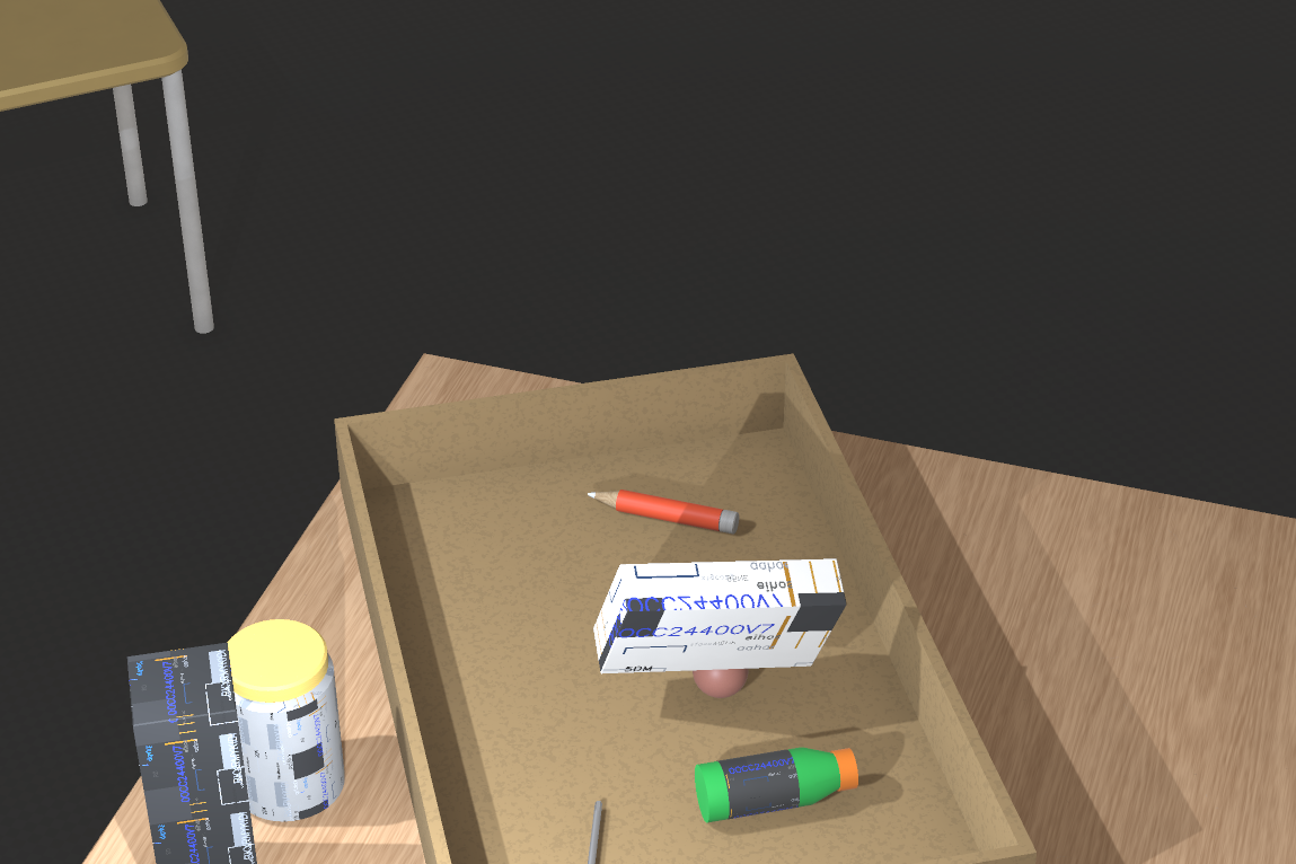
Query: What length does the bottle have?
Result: 0.12 m.
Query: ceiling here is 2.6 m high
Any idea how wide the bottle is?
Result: 0.04 m.
